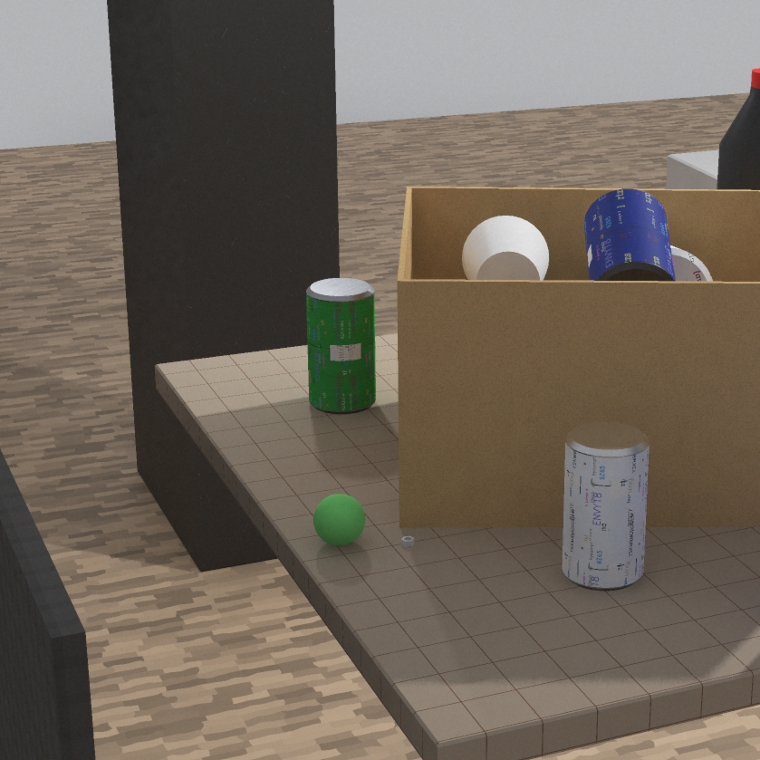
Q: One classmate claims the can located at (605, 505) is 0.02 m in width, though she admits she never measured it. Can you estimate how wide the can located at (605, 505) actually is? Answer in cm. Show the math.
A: Distance from the camera ≈ 143.6 cm
Edge pixels: (563, 505), (646, 507)
Span in pixels = √((646 − 563)² + (507 − 505)²) = 83 px
Focal length ≈ 1820 px
Actual span = distance from the camera × span in pixels ÷ focal length = 143.6 × 83 ÷ 1820 = 6.5 cm
